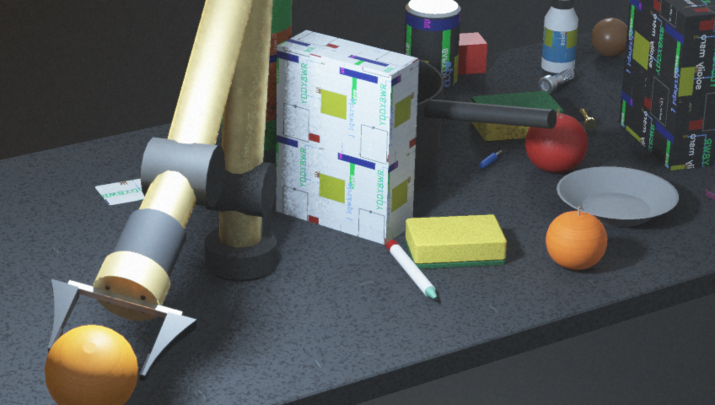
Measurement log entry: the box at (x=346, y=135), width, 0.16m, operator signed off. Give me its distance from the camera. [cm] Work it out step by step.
Physical span ≈ 16.0 cm, as given
Opposite edges: (276, 134), (414, 140)
Span in the image = √((414 − 276)² + (140 − 134)²) = 138 px
Focal length ≈ 1940 px
Distance = focal length × physical span / span in the image = 1940 × 16.0 / 138 = 224.9 cm
